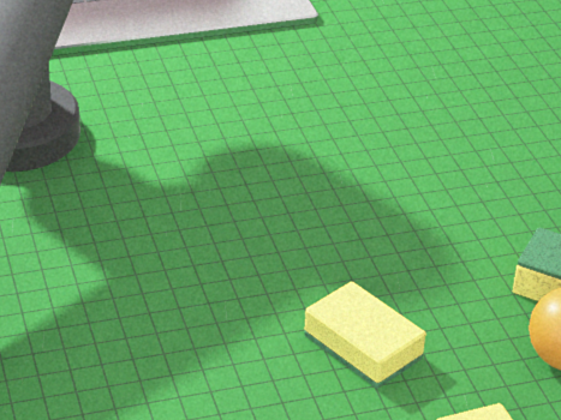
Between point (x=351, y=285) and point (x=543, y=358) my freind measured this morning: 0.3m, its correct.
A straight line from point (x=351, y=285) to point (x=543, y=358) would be 0.3m long.
